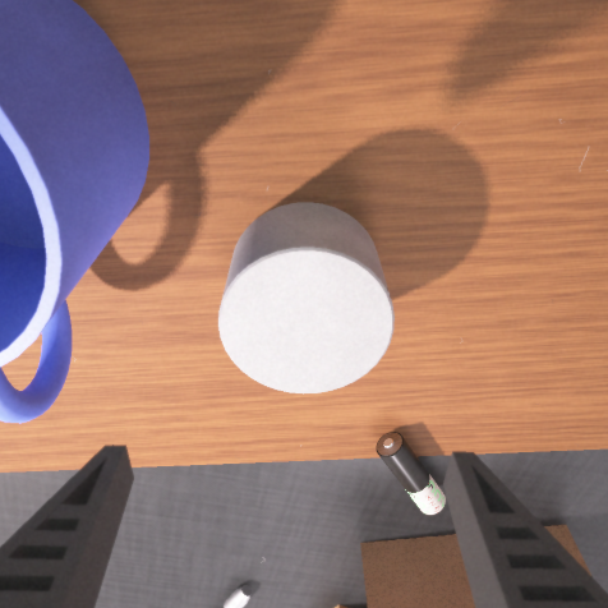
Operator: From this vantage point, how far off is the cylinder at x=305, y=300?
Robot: The camera is 15.8cm from the cylinder at x=305, y=300.
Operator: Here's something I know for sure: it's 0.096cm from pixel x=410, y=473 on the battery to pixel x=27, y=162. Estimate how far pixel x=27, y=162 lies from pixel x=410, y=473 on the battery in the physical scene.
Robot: Roughly 20.4cm. The 0.096cm figure must have the wrong number or unit.
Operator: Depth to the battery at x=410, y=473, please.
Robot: It's about 23.7cm away.
